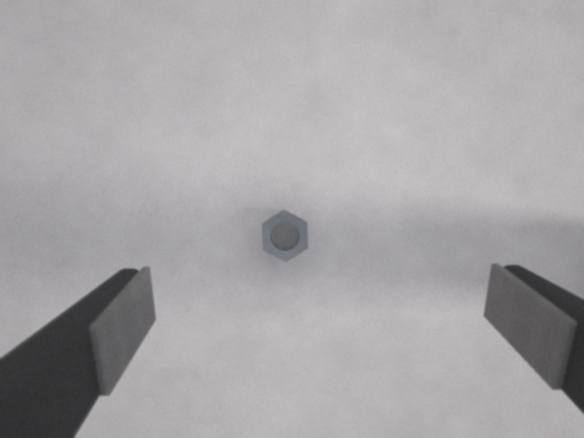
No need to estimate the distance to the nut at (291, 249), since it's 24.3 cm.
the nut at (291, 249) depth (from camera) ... 24.3 cm.
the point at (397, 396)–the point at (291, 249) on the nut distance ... 13.1 cm.
